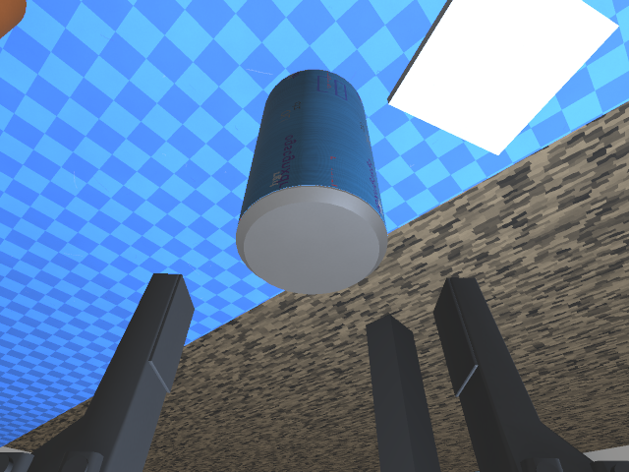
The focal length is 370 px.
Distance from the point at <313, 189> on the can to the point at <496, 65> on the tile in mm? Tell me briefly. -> ~153 mm
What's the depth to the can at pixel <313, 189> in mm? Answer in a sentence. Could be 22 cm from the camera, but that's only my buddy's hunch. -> I'd say 139 mm.
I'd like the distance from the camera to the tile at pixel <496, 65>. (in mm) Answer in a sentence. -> It's 214 mm away.
